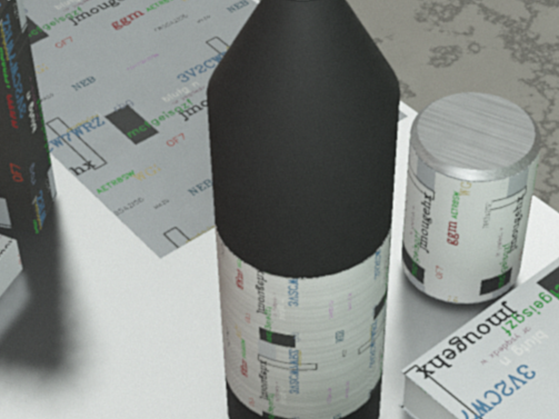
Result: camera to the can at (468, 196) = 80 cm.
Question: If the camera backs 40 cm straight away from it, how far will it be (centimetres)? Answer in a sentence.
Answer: That comes to 120 cm.

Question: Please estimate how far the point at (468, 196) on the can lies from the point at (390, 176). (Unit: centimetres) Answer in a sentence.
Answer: A string stretched from the point at (468, 196) on the can to the point at (390, 176) would measure 14.5 cm.

